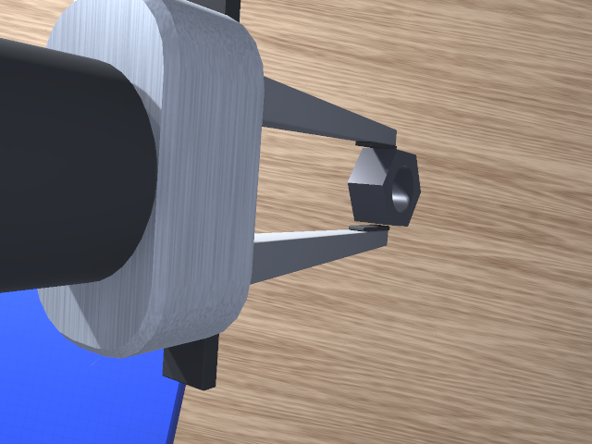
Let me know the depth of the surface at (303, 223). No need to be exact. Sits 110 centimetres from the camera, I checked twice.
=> 110 centimetres.
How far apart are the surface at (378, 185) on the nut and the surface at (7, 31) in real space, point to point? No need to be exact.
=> I get 111 centimetres.
